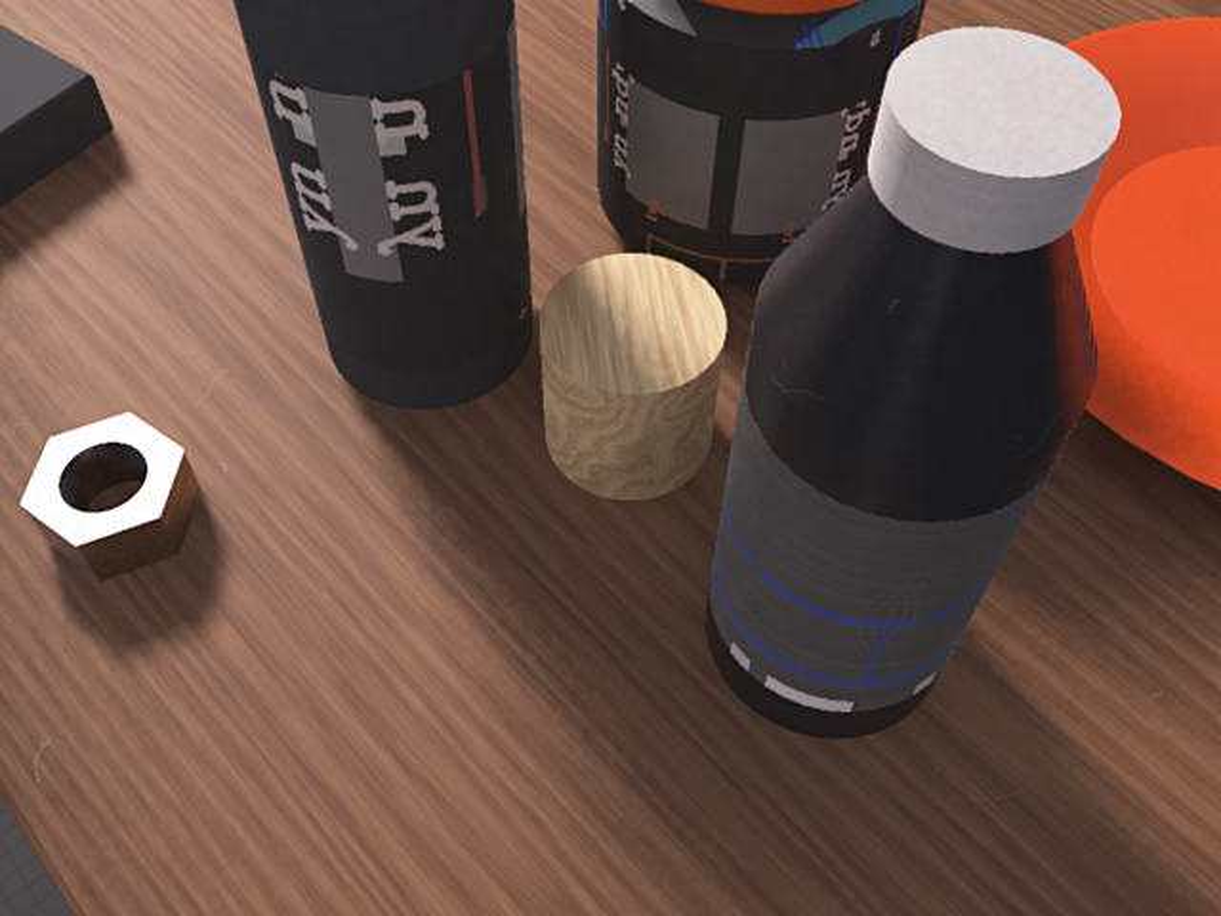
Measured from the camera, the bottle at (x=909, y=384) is 17.4 centimetres away.
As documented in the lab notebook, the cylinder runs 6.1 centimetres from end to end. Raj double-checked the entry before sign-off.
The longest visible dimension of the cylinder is 6.1 centimetres.
